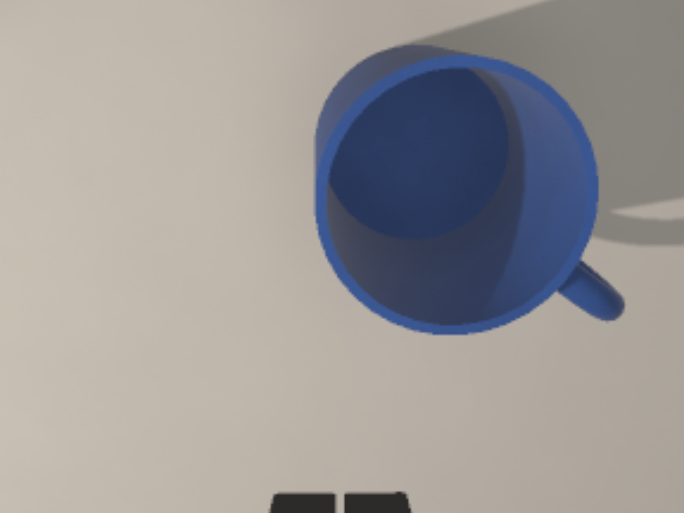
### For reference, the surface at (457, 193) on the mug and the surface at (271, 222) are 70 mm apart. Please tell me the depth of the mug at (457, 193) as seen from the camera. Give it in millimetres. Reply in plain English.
The depth is 303 mm.

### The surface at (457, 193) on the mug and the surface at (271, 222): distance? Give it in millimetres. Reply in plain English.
I get 70 mm.

